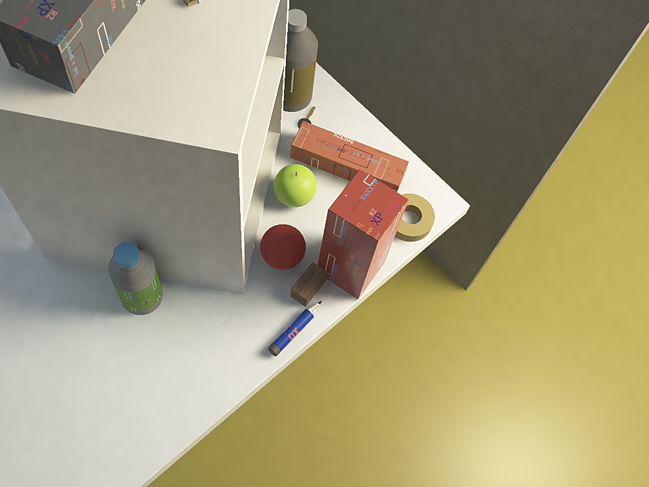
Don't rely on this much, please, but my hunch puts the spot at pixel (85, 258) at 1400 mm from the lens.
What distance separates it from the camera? About 1014 mm.
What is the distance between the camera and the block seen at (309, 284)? About 1023 mm.
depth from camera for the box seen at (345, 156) About 1105 mm.
